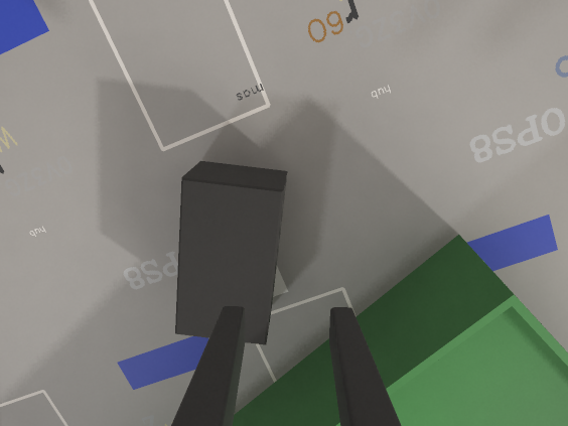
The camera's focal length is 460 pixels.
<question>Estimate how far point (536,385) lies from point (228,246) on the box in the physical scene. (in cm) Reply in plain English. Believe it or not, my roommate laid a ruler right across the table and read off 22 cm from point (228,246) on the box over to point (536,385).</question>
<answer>From what you told me, 22 cm.</answer>
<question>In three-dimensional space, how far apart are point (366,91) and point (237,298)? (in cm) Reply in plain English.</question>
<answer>Straight line: 13 cm.</answer>
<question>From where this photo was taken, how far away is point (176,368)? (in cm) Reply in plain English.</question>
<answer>30.9 cm from the camera.</answer>
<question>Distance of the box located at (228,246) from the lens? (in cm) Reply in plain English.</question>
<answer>Depth: 23.3 cm.</answer>
